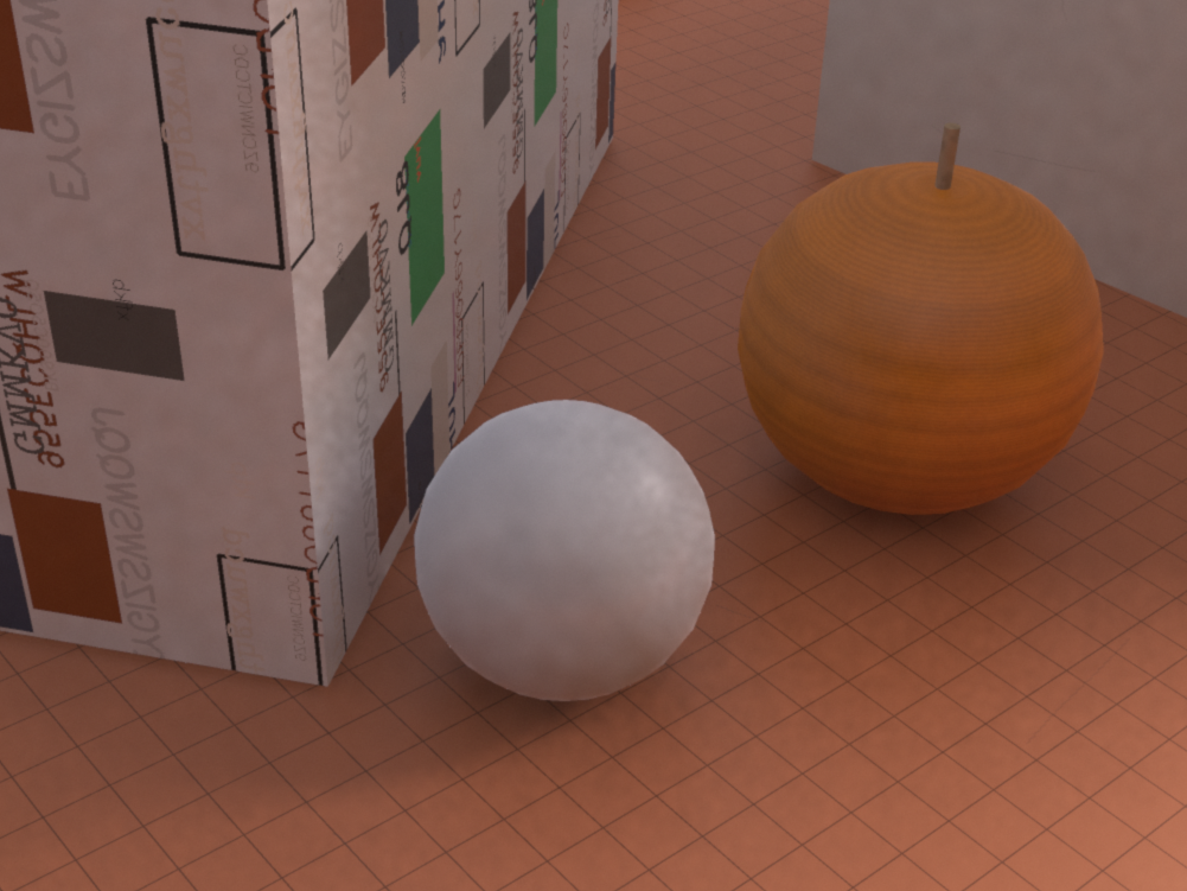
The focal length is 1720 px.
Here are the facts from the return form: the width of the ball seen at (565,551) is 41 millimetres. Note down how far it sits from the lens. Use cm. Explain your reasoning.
True size: about 4.1 cm (your figure)
Endpoints: (422, 598), (705, 503)
Apparent size = sqrt((705 - 422)^2 + (598 - 503)^2) = 299 px
Depth = focal length * true size / apparent size = 1720 * 4.1 / 299 = 23.6 cm
